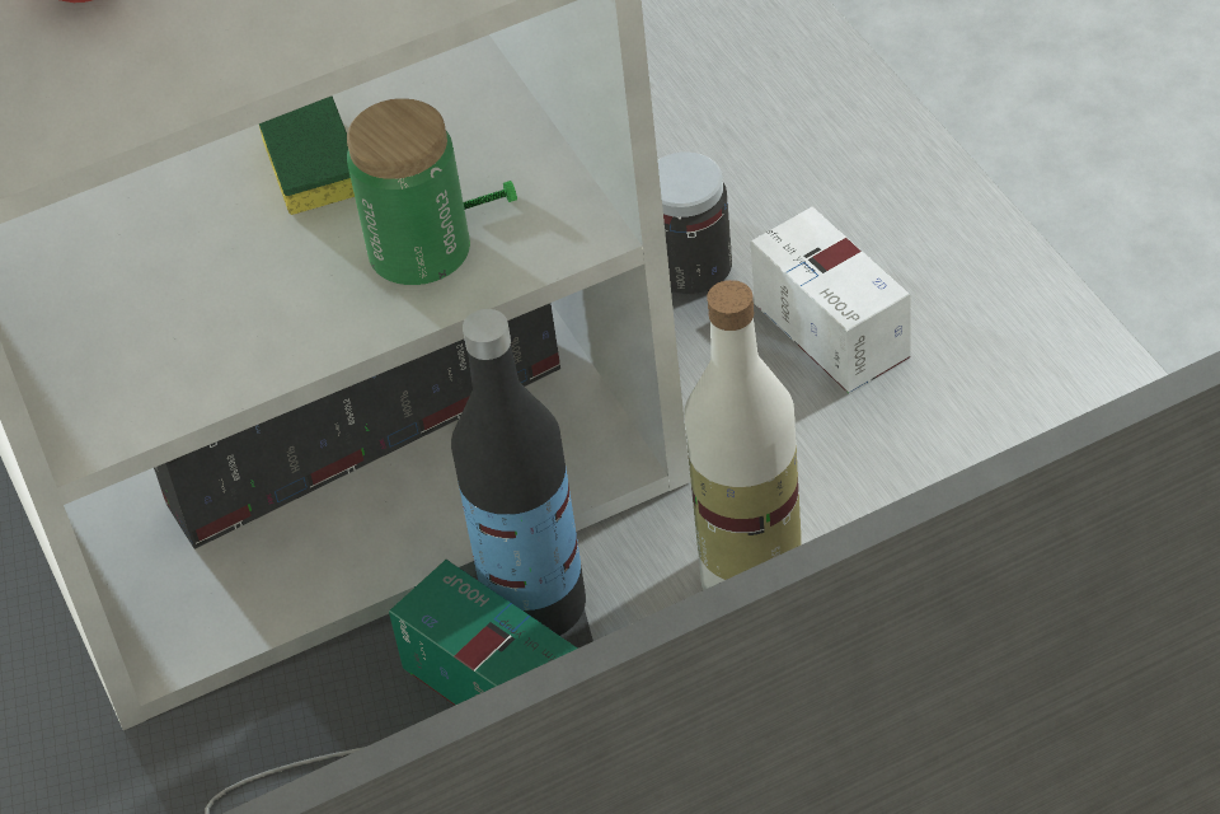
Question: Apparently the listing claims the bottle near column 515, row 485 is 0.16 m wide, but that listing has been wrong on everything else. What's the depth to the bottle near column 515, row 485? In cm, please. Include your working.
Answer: True span ≈ 7.4 cm
Opposite edges: (458, 482), (564, 465)
Apparent span = √((564 − 458)² + (482 − 465)²) = 107 px
Focal length ≈ 2670 px
Distance from the camera = focal length × true span / apparent span = 2670 × 7.4 / 107 = 184.7 cm
